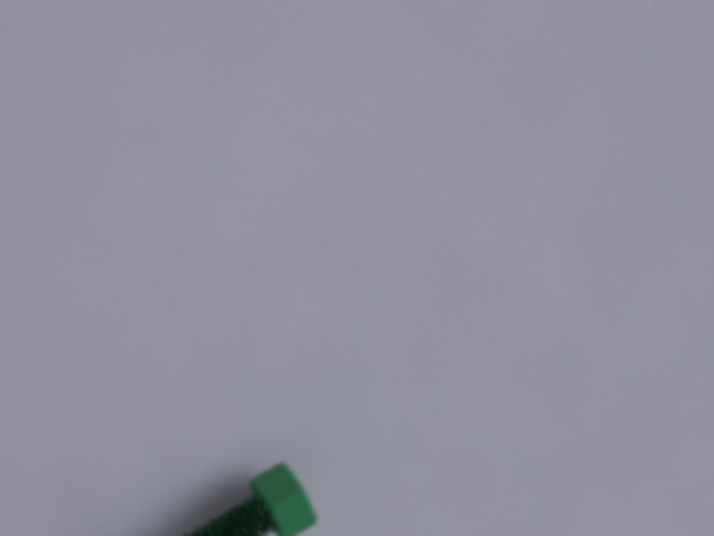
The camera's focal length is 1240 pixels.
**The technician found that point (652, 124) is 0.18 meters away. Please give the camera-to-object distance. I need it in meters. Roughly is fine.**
0.18 meters.

